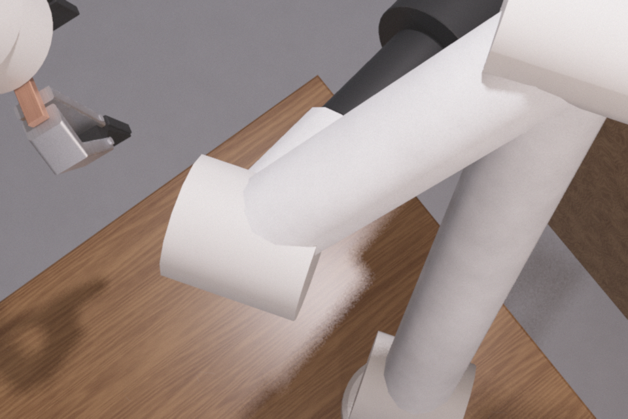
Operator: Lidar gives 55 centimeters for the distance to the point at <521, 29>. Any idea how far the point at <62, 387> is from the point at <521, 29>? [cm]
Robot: ~77.3 cm
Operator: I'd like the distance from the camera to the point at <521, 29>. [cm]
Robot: 55 cm
